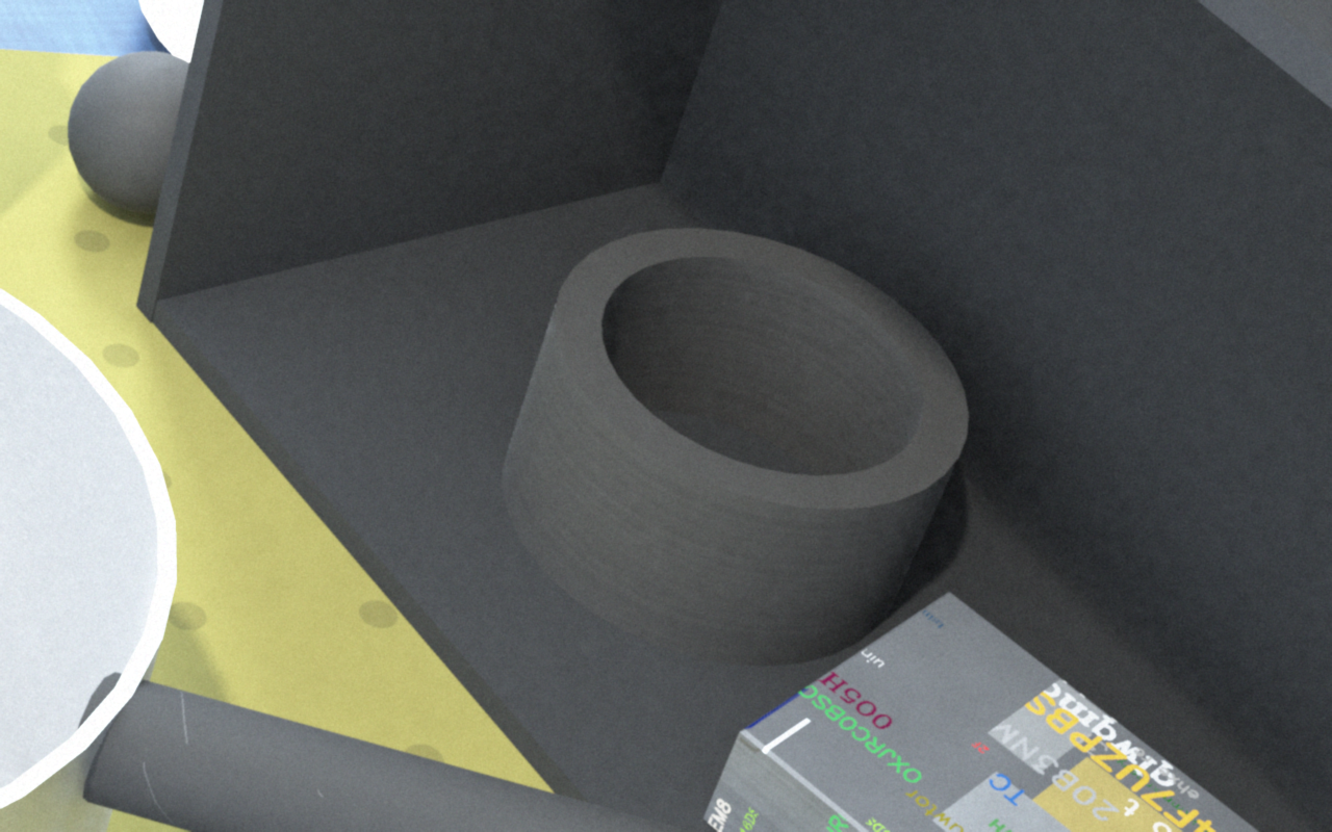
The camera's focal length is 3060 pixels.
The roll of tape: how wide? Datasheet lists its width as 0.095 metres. No need to estimate: it's 0.095 metres.
